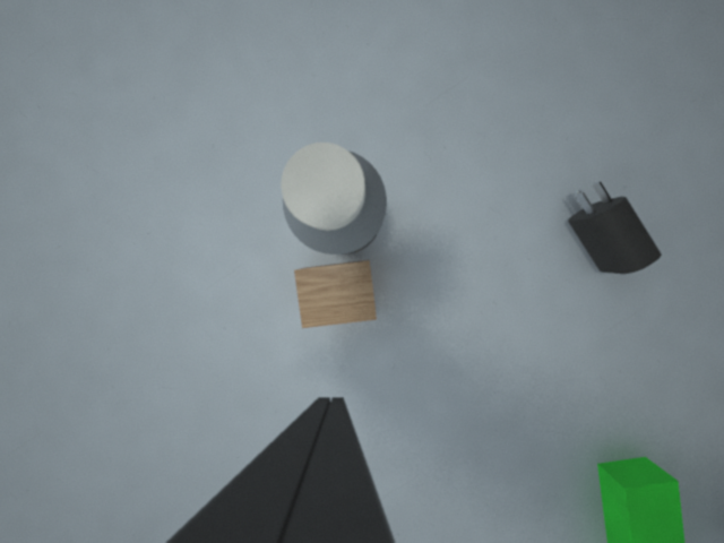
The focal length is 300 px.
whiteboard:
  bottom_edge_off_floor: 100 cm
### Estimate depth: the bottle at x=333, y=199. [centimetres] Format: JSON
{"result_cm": 10.7}

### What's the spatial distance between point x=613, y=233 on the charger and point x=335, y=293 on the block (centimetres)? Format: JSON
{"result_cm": 18.2}

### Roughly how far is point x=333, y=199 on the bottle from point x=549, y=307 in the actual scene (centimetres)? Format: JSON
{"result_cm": 20.2}

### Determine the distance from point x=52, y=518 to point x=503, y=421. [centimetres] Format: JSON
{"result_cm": 38.1}

